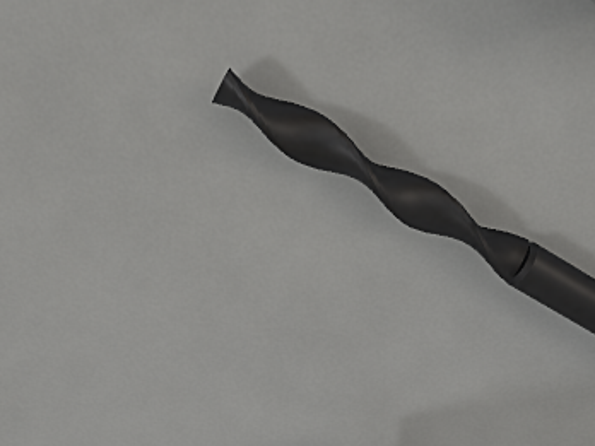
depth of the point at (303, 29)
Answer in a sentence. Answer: The z-distance from the camera to the point at (303, 29) is 11.1cm.
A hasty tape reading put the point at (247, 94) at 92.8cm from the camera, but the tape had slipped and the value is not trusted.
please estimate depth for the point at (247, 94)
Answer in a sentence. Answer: The range from the camera to the point at (247, 94) is 10.9cm.
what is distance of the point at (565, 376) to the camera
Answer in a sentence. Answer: The depth of the point at (565, 376) is 13.4cm.
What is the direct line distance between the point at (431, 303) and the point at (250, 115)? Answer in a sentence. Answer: The vector from the point at (431, 303) to the point at (250, 115) has a length of 4.9cm.
